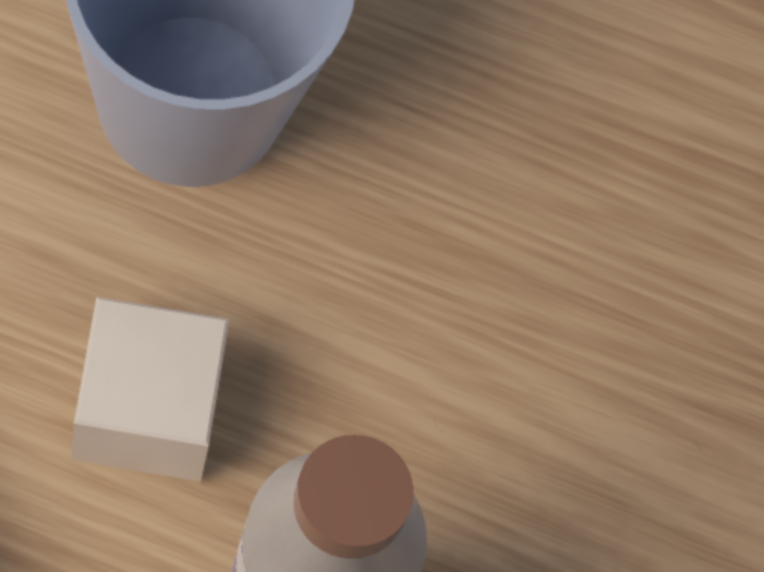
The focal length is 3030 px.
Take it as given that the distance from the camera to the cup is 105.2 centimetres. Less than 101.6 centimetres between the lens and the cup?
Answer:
No
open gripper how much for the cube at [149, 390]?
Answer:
4.3 centimetres
